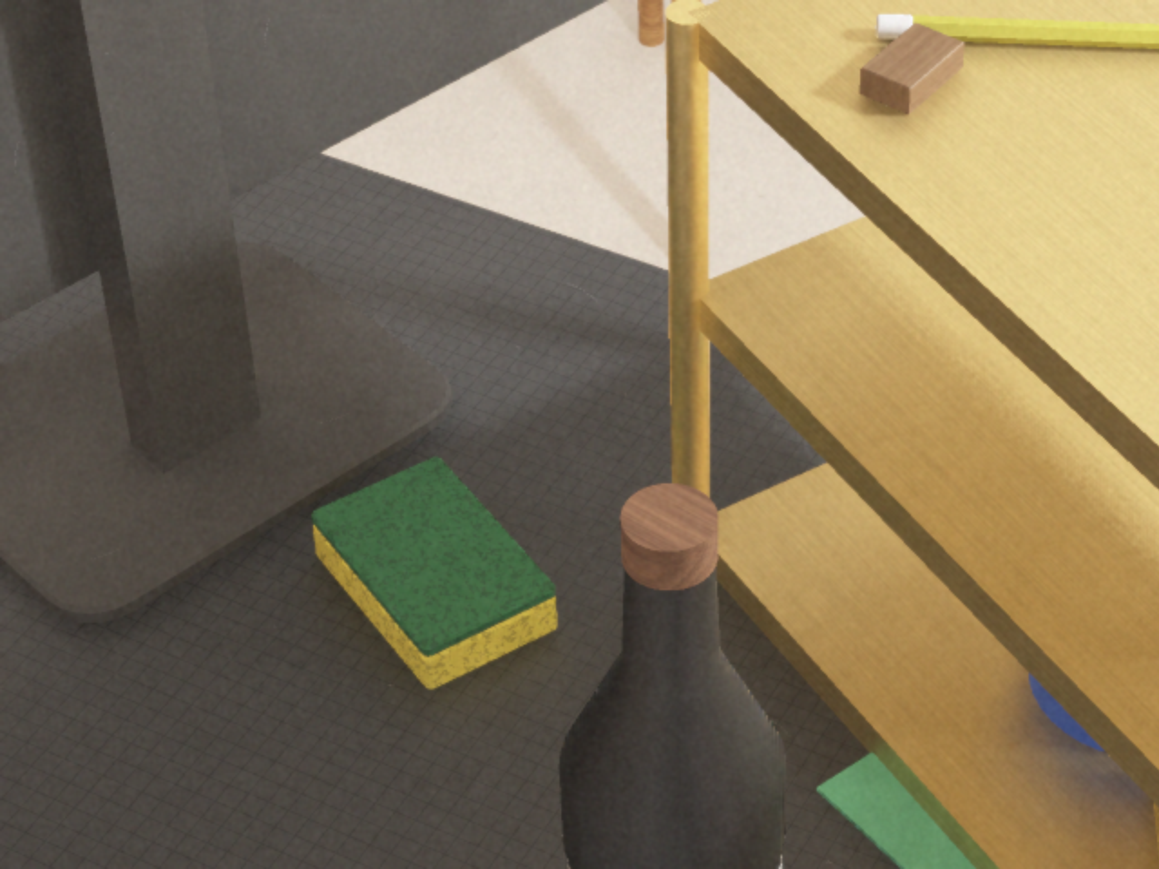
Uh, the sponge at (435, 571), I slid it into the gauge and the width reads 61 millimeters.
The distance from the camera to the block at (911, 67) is 933 millimeters.
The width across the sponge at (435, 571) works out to 61 millimeters.
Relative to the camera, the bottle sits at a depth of 816 millimeters.
